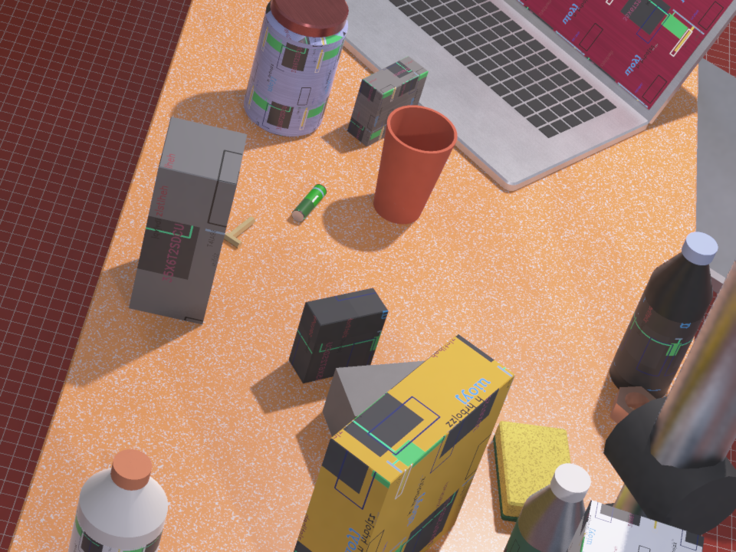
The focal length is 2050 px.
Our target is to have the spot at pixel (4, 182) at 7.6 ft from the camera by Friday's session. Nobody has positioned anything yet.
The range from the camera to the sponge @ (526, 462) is 6 ft.
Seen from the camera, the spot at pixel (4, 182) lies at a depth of 10.5 ft.
